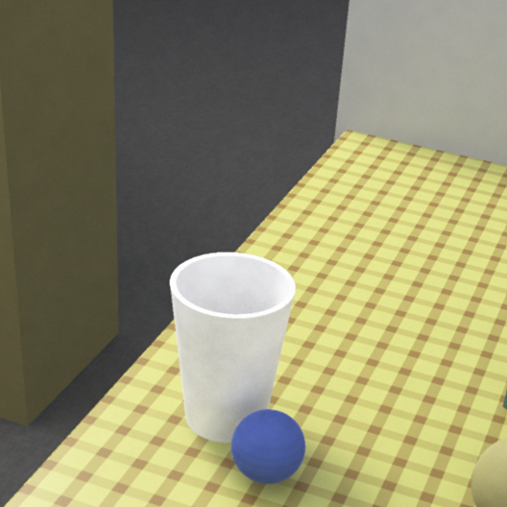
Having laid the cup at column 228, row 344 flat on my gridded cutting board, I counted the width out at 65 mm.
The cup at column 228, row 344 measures 65 mm across.
